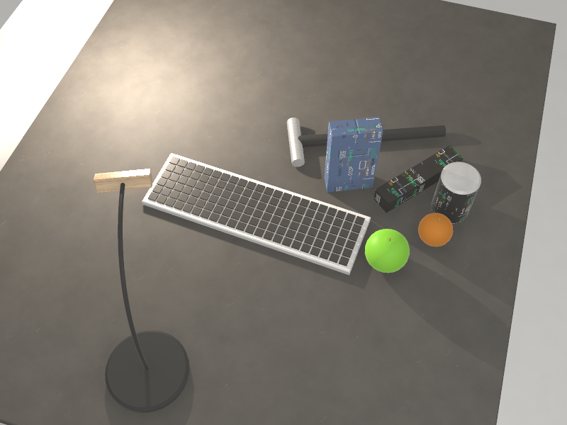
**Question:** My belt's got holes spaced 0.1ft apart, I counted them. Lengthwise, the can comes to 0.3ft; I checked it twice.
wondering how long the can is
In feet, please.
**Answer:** No need to estimate: it's 0.3ft.

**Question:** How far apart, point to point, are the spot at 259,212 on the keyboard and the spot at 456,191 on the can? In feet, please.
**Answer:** I get 1.1ft.

